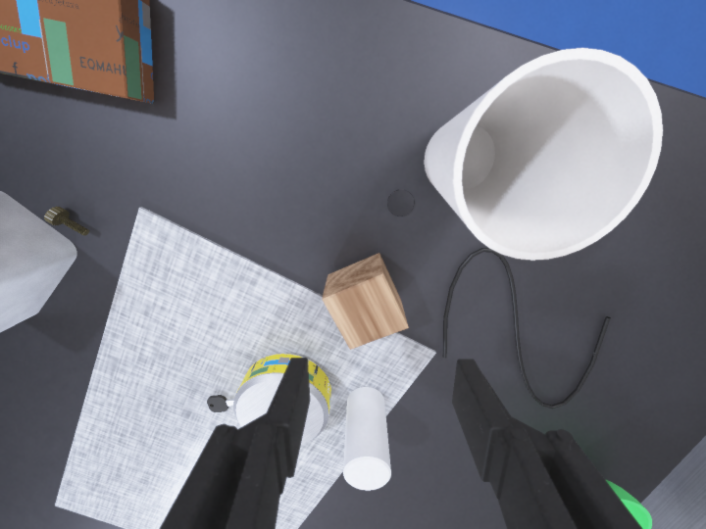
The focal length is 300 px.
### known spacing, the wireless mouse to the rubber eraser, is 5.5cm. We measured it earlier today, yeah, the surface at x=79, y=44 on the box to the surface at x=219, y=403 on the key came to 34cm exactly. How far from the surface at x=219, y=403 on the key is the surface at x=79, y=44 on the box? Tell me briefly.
Straight line: 34cm.

